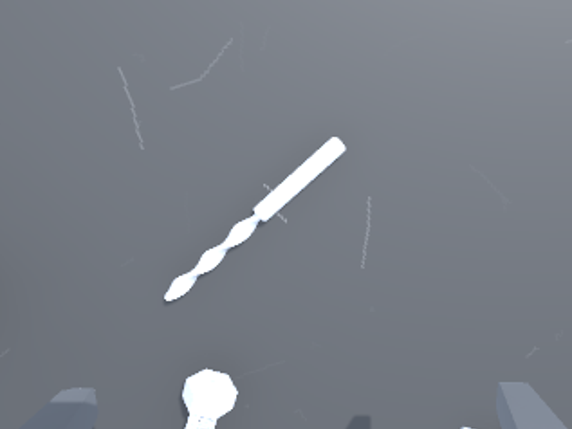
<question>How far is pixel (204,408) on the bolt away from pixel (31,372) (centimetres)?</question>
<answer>5.3 centimetres</answer>
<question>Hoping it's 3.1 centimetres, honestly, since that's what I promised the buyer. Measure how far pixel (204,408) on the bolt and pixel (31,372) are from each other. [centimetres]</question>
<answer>5.3 centimetres</answer>
